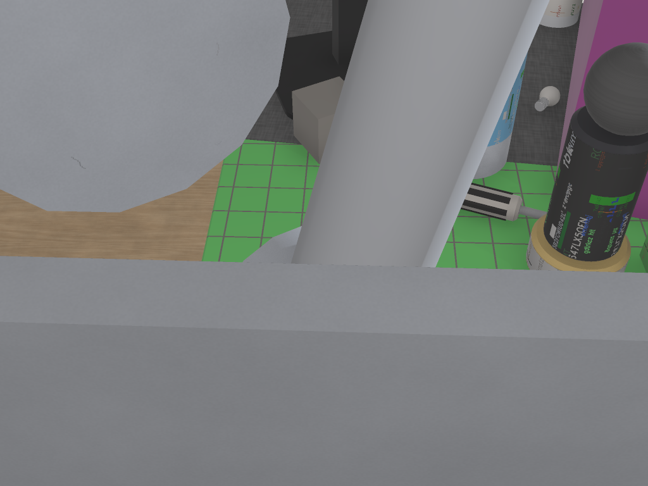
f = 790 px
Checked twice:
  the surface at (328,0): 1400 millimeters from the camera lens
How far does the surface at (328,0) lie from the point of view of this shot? I'll go with the given 1400 millimeters.
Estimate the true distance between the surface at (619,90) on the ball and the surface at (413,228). I get 317 millimeters.
